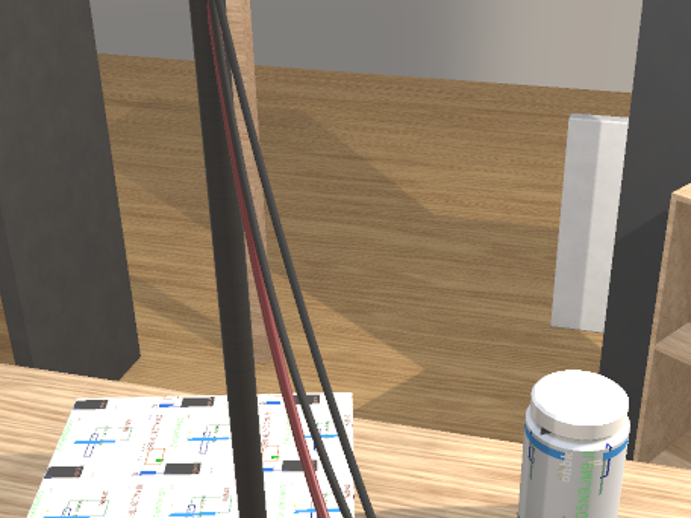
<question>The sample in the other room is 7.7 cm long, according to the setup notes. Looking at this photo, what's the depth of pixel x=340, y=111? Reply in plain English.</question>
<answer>Pixel x=340, y=111 is at a depth of 455.5 cm.</answer>
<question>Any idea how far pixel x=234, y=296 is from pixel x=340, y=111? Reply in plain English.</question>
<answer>The vector from pixel x=234, y=296 to pixel x=340, y=111 has a length of 415.9 cm.</answer>
